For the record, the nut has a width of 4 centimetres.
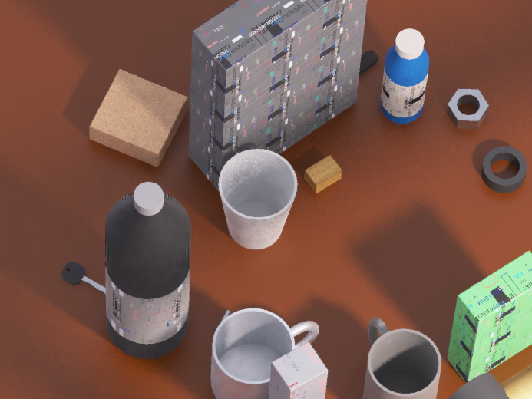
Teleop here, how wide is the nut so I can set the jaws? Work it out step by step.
Physical size ≈ 4.0 cm, as given
No estimate is needed, so the answer is 4.0 cm.
